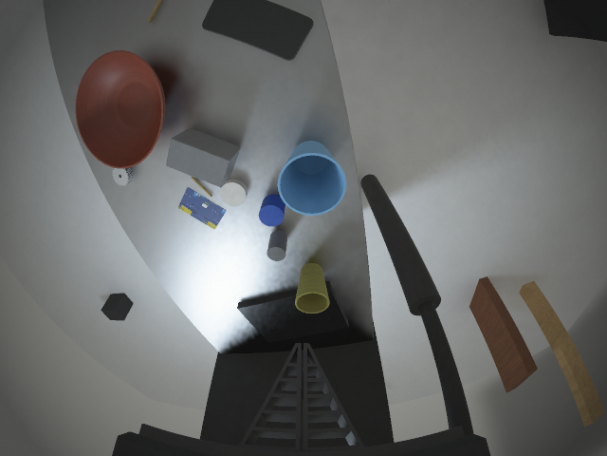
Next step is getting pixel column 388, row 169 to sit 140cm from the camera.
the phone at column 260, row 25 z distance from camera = 27cm
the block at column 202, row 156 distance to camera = 32cm
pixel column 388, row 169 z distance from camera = 116cm
